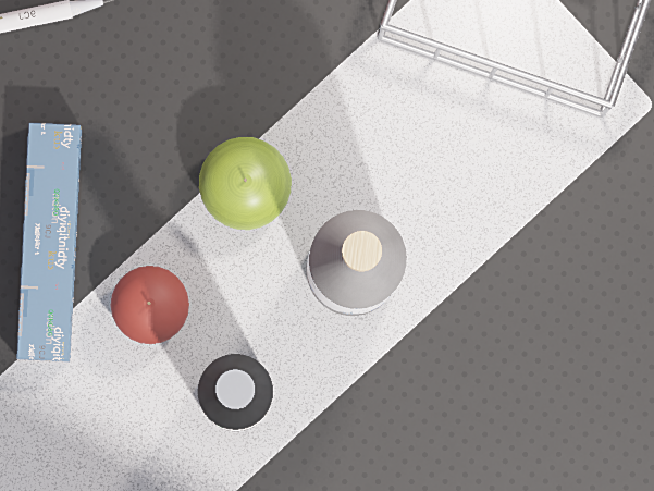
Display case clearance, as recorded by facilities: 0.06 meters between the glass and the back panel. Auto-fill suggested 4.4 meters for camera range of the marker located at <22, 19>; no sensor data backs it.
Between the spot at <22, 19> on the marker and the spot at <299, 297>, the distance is 0.3 meters.
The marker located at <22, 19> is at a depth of 3.6 meters.
